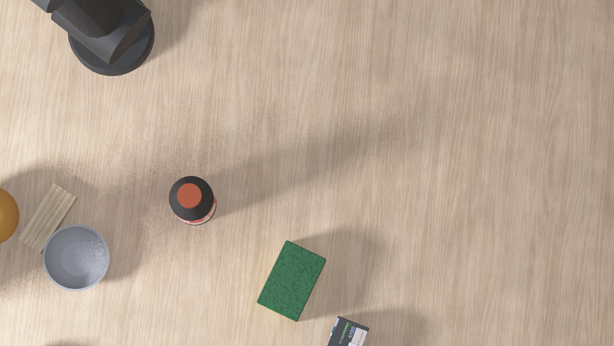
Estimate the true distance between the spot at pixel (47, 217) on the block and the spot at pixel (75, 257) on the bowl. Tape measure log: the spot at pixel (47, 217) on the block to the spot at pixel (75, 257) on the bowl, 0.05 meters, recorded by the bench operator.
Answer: 0.05 meters
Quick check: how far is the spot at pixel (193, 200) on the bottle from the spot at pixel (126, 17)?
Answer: 0.19 meters
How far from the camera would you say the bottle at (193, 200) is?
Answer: 2.07 meters
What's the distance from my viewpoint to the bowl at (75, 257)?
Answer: 2.17 meters
